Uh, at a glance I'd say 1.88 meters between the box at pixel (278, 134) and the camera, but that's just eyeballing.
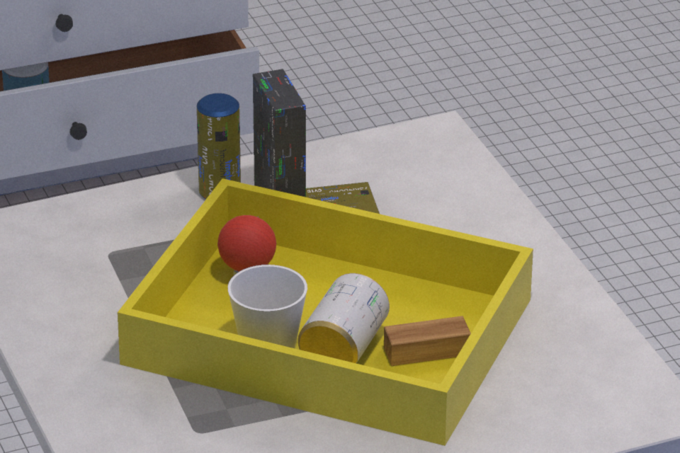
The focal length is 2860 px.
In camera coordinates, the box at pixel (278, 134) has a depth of 3.44 meters.
